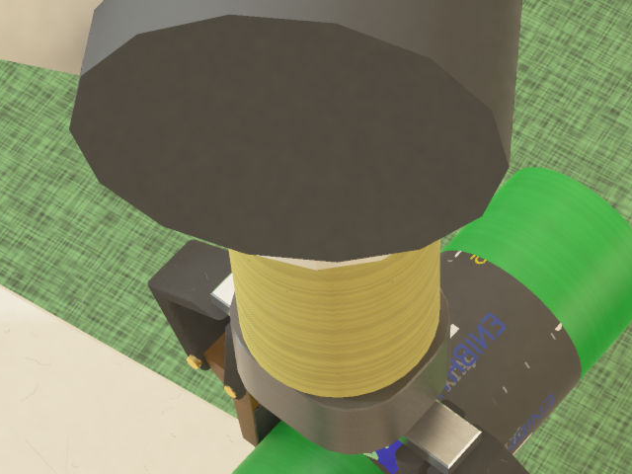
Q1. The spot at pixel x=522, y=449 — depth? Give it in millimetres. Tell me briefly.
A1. Looks like 1773mm.

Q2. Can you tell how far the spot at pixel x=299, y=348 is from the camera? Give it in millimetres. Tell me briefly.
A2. Roughly 567mm.

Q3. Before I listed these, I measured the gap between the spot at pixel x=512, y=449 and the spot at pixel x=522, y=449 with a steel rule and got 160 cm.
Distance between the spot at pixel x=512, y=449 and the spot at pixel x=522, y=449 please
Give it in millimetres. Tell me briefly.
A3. 1600mm

